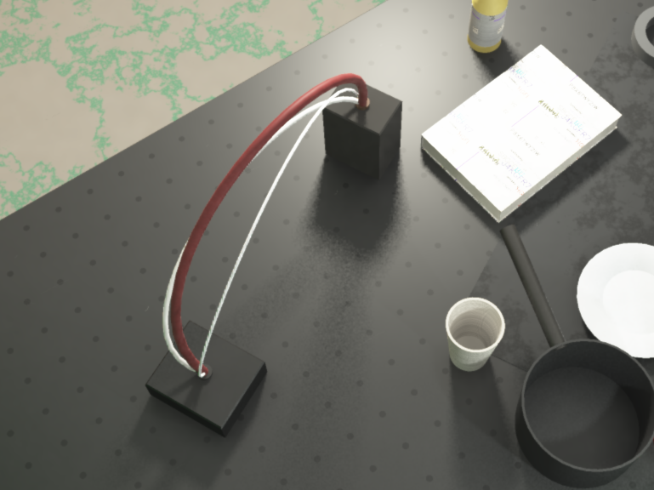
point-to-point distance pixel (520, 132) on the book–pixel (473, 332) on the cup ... 0.32 meters
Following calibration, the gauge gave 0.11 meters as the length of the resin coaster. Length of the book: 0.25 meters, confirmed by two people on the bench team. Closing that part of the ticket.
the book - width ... 0.17 meters
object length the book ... 0.25 meters
